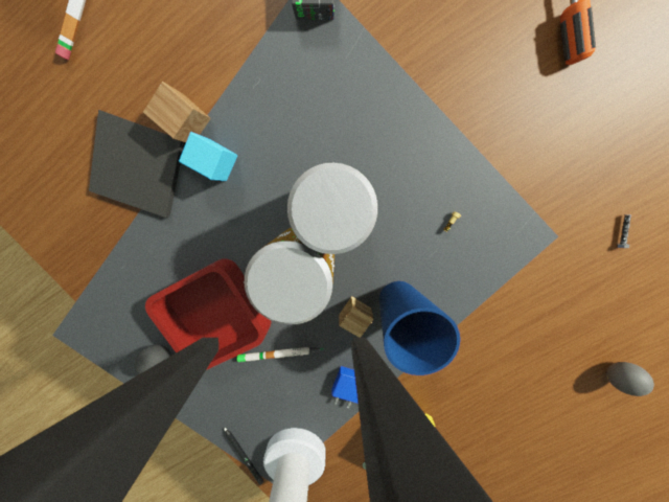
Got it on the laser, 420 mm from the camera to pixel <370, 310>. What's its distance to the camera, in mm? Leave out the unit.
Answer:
420
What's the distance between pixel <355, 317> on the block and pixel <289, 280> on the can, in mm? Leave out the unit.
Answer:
164
